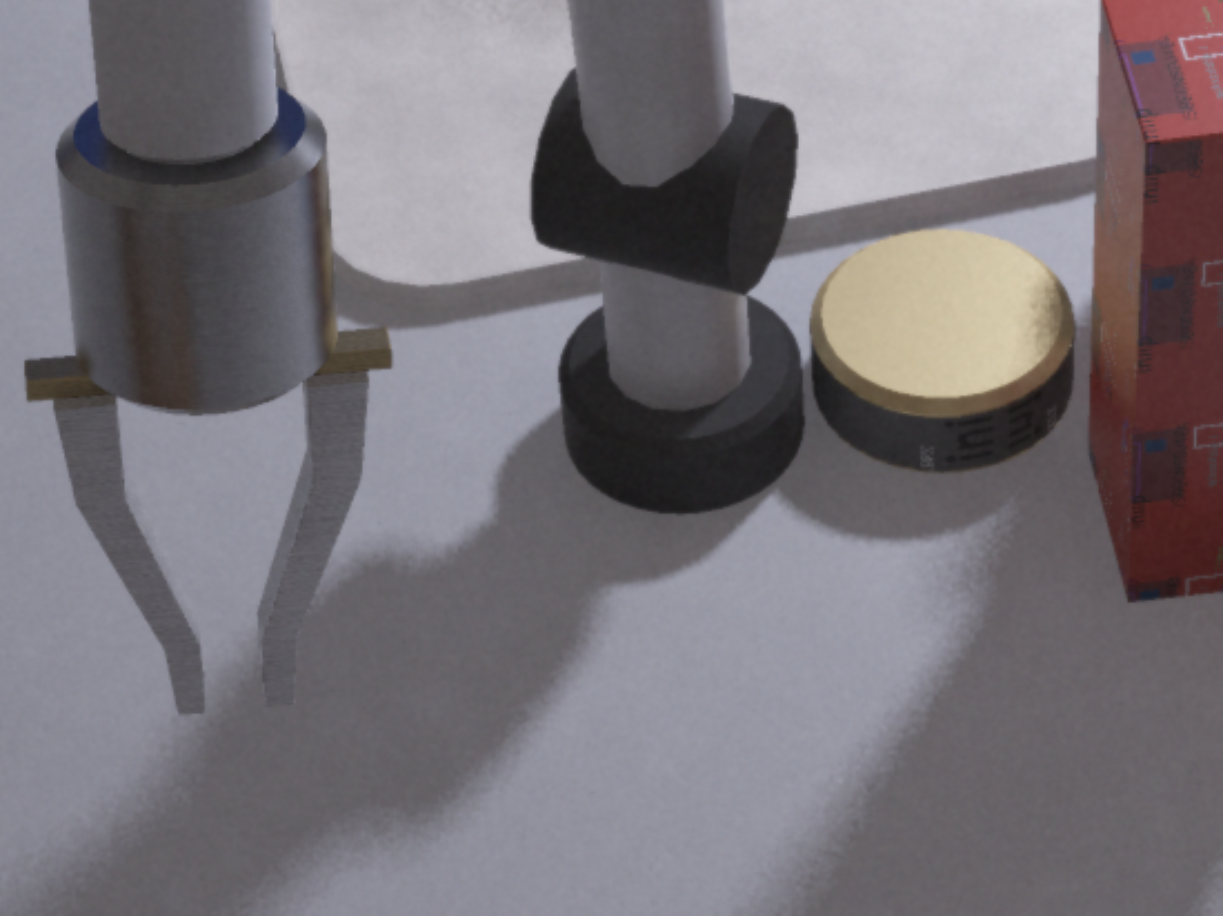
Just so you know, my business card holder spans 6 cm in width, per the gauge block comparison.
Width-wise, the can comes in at 8 cm.
